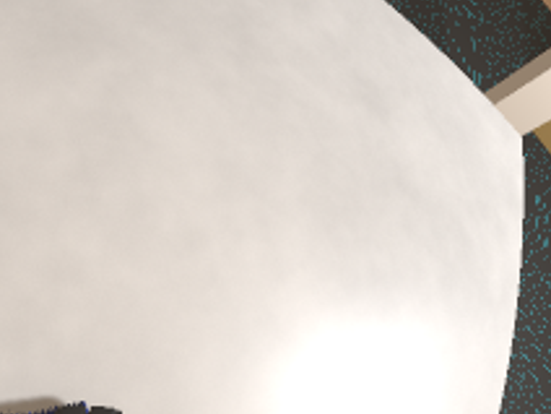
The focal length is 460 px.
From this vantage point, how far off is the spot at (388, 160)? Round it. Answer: 0.31 meters
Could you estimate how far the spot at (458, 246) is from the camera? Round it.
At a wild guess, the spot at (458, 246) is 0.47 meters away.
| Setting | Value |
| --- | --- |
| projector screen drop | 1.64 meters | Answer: 0.32 meters
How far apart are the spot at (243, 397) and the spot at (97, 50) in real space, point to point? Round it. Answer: 0.19 meters
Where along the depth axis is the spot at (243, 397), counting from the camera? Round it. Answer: 0.2 meters
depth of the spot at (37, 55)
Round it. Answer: 0.2 meters
